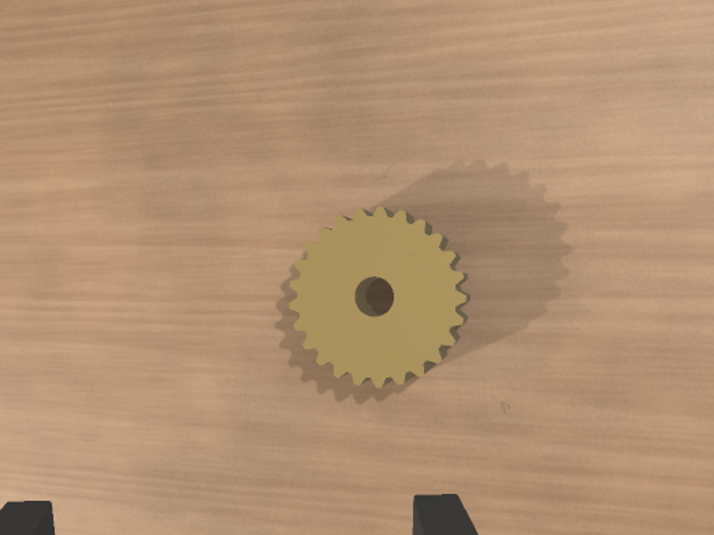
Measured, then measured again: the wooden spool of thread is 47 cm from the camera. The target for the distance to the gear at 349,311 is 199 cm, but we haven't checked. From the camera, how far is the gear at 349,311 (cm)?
19.4
